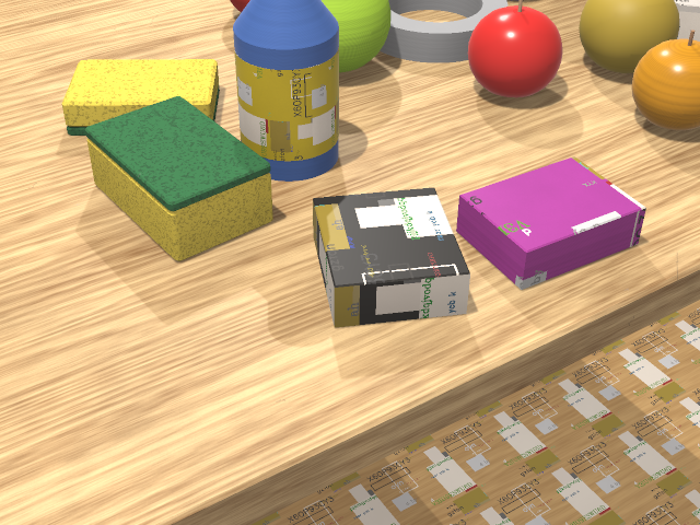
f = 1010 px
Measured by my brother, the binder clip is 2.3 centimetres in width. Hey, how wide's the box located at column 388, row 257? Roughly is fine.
8 centimetres wide.
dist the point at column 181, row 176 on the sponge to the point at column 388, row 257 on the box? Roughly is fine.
13 centimetres
